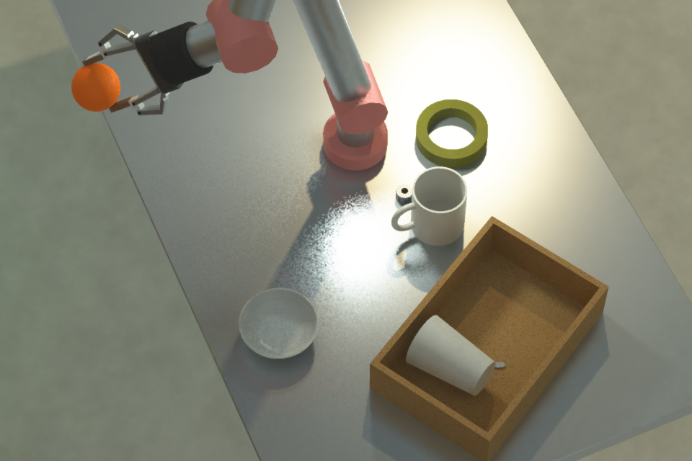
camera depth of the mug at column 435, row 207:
294cm
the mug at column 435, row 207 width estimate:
9cm
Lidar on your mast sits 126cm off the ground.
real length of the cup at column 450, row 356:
12cm
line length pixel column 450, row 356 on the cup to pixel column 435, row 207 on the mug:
30cm
